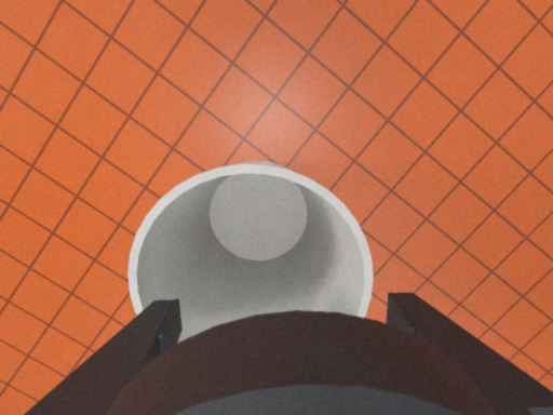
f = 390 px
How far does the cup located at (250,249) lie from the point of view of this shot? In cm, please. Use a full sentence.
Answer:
Relative to the camera, the cup located at (250,249) sits at a depth of 22 centimeters.
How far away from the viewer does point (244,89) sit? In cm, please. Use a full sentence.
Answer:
The camera is separated from point (244,89) by 20 centimeters.
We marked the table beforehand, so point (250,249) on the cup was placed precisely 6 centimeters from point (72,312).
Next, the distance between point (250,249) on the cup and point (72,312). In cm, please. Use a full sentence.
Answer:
Between point (250,249) on the cup and point (72,312), the distance is 6 centimeters.
